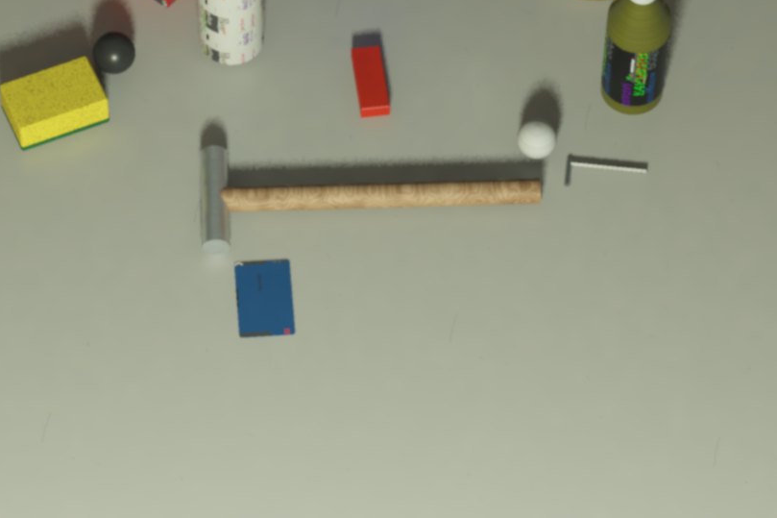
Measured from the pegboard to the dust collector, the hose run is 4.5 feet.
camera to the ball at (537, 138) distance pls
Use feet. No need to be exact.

About 14 feet

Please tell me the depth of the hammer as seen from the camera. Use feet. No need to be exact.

About 13 feet

